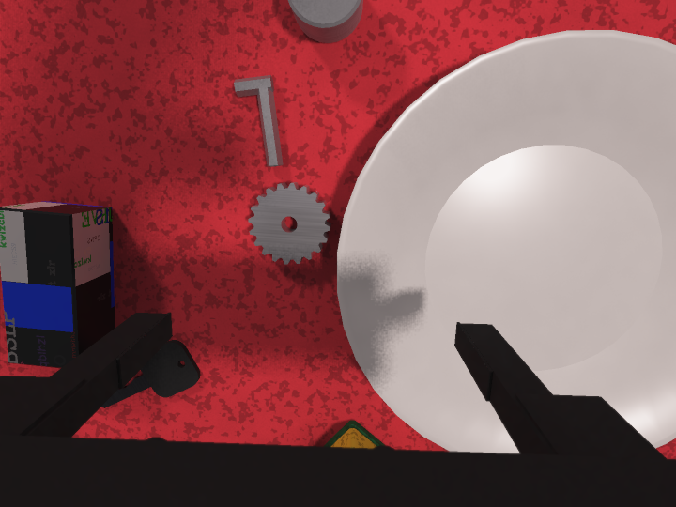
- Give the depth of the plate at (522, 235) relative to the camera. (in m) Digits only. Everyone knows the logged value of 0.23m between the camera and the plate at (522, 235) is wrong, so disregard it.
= 0.197
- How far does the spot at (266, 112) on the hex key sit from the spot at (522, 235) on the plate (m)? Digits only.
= 0.129
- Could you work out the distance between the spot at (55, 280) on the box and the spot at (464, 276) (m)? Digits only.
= 0.181
